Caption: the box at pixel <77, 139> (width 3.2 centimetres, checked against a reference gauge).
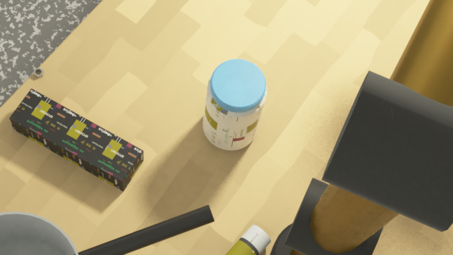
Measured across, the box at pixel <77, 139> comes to 3.2 centimetres.
